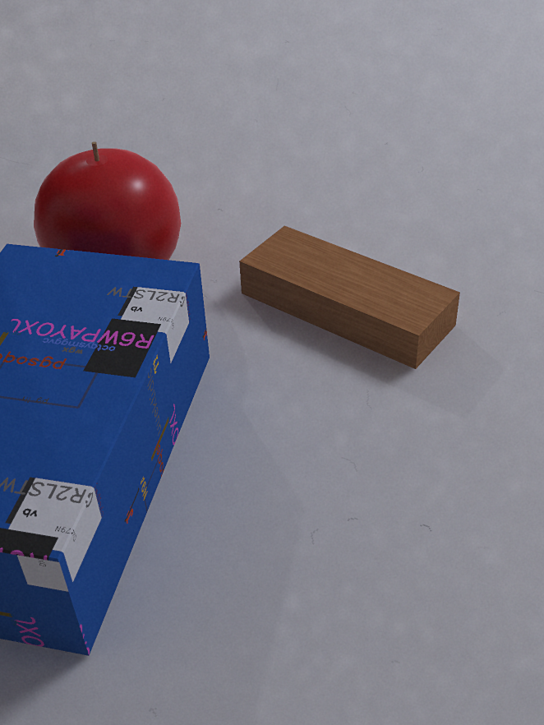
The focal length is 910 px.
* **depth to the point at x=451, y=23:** 31 inches.
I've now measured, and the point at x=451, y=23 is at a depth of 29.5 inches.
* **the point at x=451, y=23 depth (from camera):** 29.5 inches.
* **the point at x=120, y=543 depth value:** 13.7 inches.
